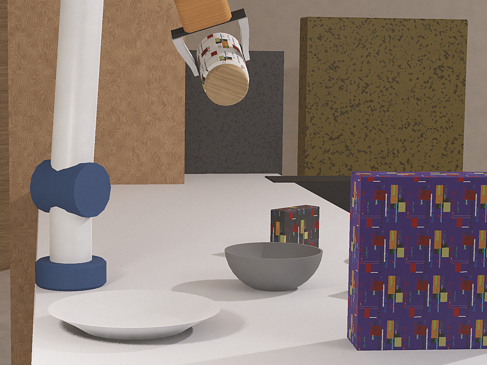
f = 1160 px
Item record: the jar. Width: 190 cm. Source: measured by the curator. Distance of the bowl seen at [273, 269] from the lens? about 155 cm
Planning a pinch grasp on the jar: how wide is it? About 7 cm, going by the photo. Is 190 cm a typo?
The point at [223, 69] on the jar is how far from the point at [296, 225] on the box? about 28 cm
